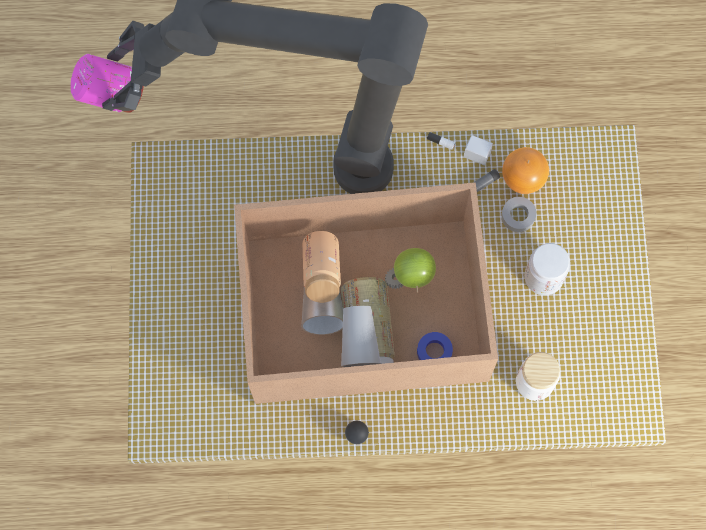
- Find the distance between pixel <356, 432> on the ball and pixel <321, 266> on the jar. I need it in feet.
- 0.9 feet.
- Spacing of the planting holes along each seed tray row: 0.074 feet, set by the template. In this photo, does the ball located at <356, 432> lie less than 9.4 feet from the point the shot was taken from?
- Yes.
